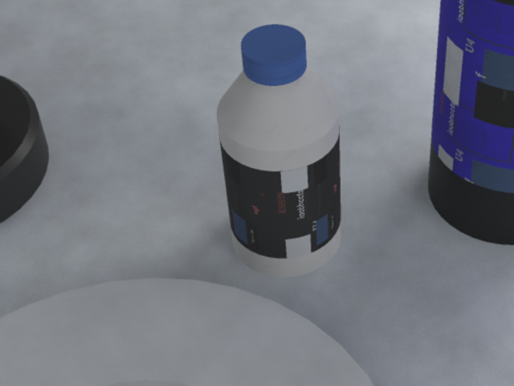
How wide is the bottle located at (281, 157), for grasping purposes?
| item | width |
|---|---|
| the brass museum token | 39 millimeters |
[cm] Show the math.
Distance from the camera ≈ 49.7 cm
Endpoints: (221, 153), (338, 148)
Size in the image = √((338 − 221)² + (153 − 148)²) = 117 px
Focal length ≈ 1020 px
Physical size = distance from the camera × size in the image ÷ focal length = 49.7 × 117 ÷ 1020 = 5.7 cm
